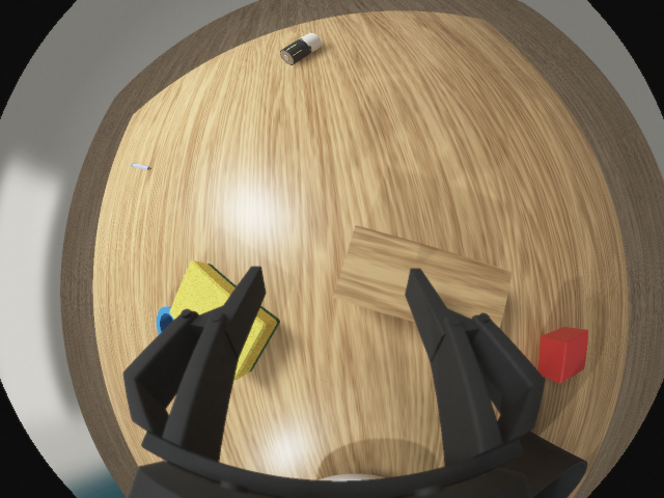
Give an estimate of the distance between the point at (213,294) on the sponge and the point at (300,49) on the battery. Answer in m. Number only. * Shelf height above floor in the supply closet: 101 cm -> 0.351
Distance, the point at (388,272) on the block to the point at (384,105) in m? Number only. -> 0.2
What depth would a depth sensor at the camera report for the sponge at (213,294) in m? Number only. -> 0.177
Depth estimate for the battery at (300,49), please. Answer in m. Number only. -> 0.235
